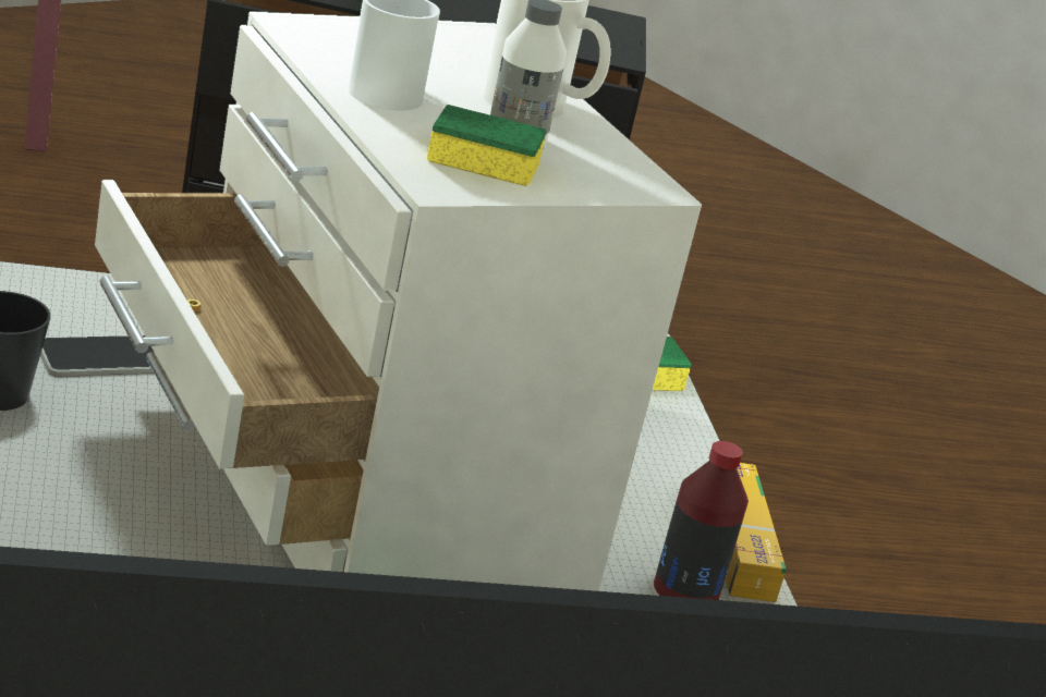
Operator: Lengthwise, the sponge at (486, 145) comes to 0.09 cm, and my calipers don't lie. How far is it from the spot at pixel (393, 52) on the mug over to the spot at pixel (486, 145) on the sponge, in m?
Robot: 0.15 m.
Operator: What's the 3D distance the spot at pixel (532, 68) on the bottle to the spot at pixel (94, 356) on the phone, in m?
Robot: 0.66 m.
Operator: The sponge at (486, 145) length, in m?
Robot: That 0.09 cm doesn't fit this picture. I'd estimate 0.09 m.
